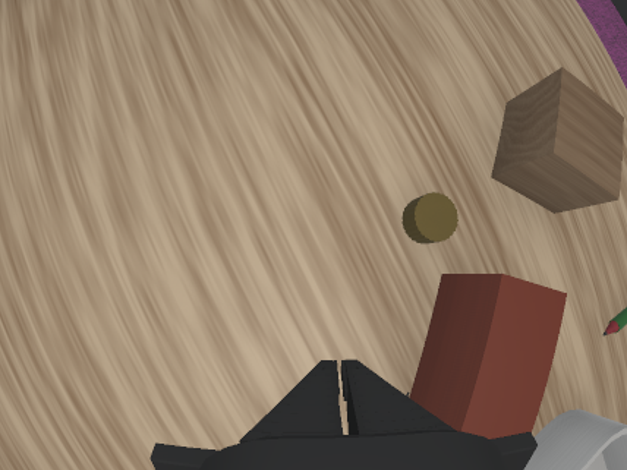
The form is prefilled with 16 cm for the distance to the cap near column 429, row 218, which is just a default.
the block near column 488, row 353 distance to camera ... 14 cm.
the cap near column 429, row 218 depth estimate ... 18 cm.
